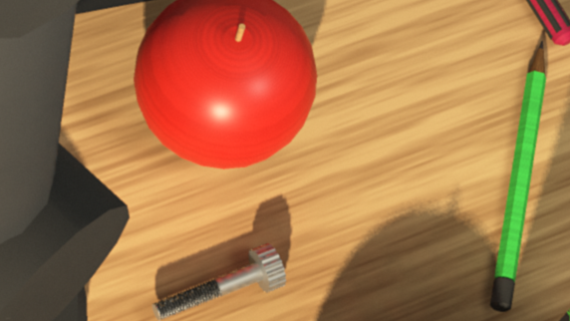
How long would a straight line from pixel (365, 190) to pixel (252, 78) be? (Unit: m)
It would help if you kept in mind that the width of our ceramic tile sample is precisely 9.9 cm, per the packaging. The distance from pixel (365, 190) to pixel (252, 78) is 0.091 metres.
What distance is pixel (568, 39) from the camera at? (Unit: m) Measured from the camera, pixel (568, 39) is 0.882 metres away.
